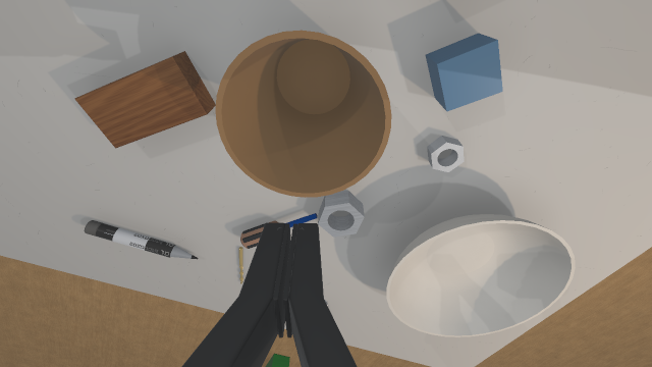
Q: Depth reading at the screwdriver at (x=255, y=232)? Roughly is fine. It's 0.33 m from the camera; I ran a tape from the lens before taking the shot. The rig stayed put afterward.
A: 0.33 m
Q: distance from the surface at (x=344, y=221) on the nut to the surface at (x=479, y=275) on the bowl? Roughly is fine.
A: about 0.19 m
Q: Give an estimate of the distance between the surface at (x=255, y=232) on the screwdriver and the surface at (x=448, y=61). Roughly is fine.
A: about 0.25 m
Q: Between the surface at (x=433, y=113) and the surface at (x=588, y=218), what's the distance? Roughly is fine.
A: about 0.23 m
